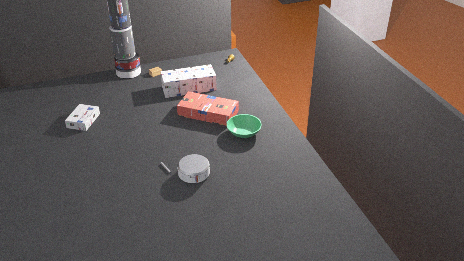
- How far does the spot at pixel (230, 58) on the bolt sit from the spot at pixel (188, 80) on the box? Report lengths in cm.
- about 26 cm
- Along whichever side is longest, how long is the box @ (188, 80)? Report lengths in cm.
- about 18 cm
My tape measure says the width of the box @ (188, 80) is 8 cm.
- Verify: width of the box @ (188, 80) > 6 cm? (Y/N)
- Y
